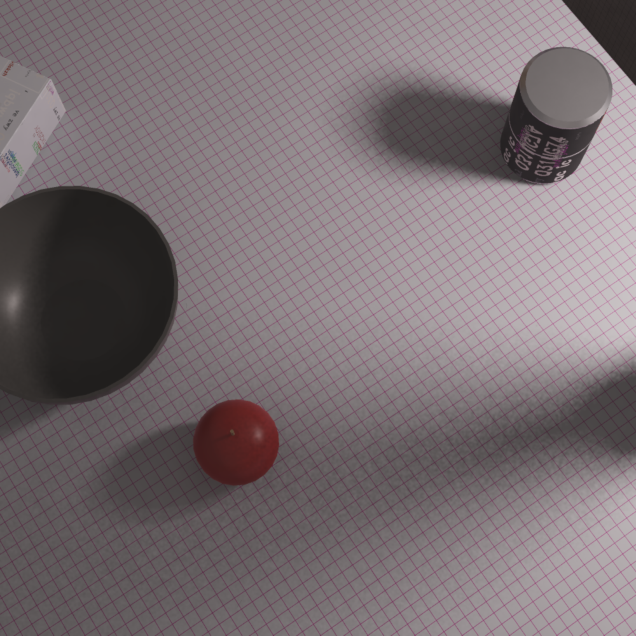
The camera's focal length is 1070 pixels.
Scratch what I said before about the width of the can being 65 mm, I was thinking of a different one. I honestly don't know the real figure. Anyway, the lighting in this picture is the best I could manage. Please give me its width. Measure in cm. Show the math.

Depth ≈ 86.6 cm
Edges: (514, 95), (594, 135)
Size in the image = sqrt((594 - 514)^2 + (135 - 95)^2) = 89 px
True size = depth * size in the image / focal length = 86.6 * 89 / 1070 = 7.2 cm
